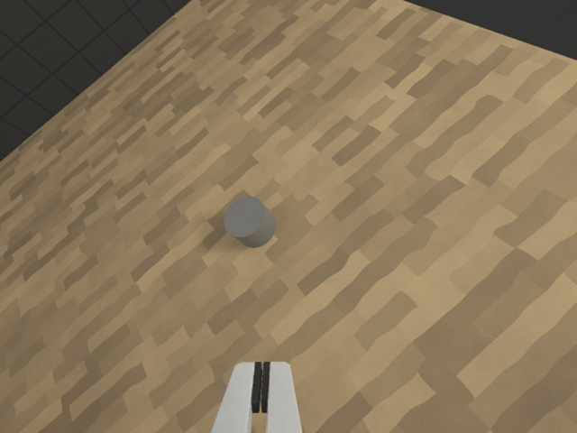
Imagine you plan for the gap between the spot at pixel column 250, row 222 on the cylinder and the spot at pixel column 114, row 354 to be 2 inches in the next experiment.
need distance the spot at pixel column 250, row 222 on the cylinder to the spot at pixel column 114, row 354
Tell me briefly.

Looks like 5 inches.

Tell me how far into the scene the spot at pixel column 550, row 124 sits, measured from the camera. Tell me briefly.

Depth: 8 inches.

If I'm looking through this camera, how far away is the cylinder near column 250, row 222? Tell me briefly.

Approximately 8 inches.

